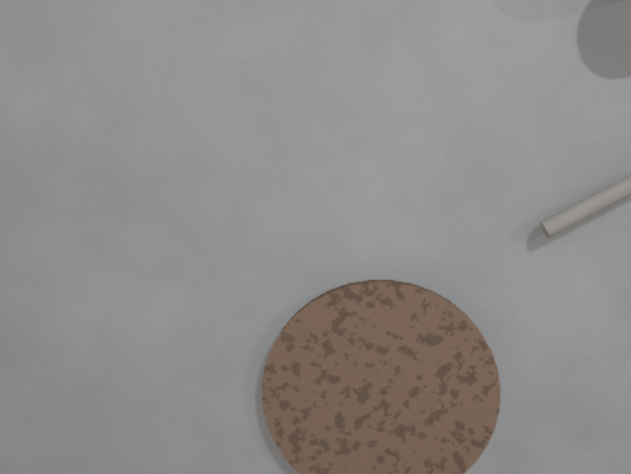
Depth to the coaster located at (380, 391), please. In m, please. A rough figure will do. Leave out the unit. 0.2
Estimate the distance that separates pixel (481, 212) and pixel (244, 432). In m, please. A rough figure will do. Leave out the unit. 0.12
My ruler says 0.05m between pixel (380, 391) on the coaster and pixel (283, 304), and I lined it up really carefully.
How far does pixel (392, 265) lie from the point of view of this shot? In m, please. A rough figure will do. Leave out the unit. 0.2
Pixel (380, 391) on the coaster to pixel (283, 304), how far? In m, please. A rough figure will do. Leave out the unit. 0.05
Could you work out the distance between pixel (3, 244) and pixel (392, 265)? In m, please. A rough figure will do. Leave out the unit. 0.15
